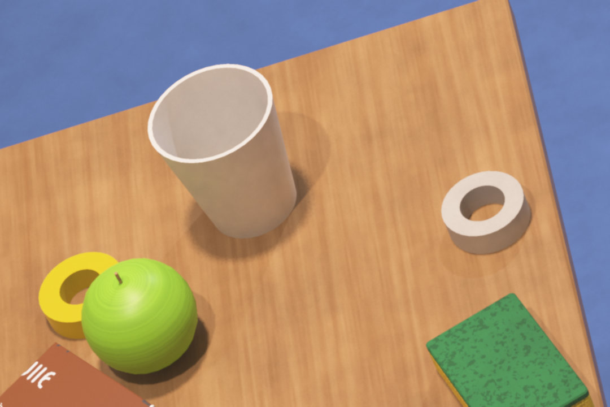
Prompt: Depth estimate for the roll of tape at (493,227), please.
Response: 203 cm.

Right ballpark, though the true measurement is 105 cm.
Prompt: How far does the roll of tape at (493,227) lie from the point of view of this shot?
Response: 105 cm.

